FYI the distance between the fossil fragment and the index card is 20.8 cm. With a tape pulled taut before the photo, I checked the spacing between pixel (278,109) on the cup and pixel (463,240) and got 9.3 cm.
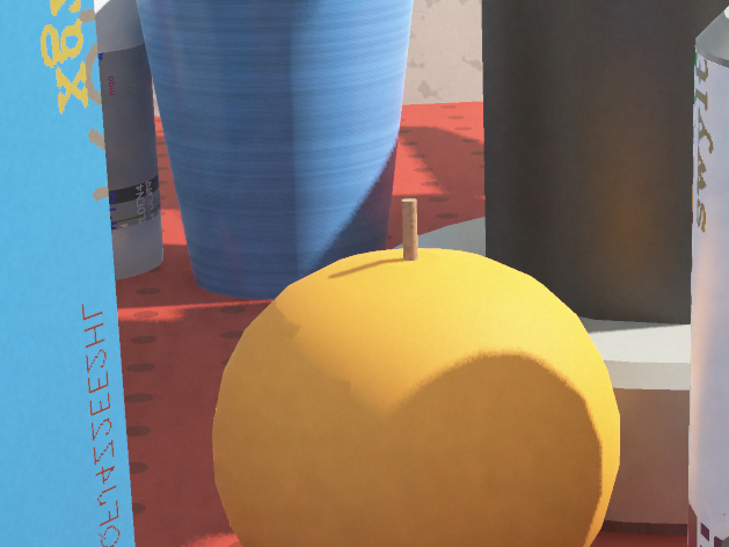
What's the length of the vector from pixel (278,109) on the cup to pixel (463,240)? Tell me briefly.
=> The stated value is 9.3 cm.
